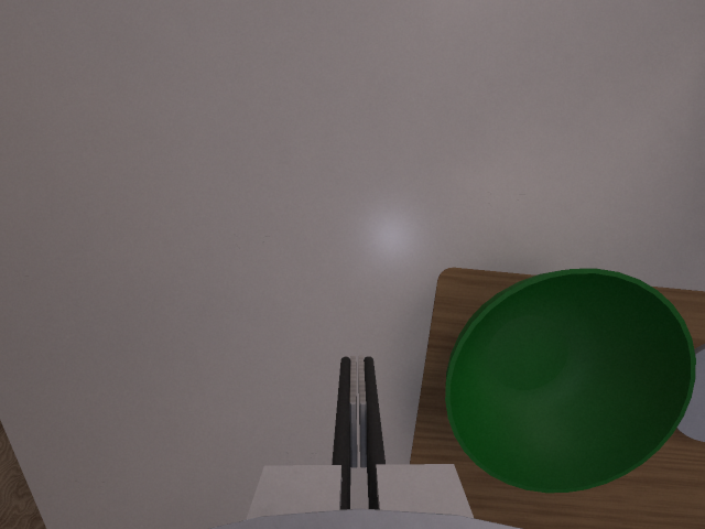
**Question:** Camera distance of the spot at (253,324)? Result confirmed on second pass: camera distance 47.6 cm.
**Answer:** 47.6 cm

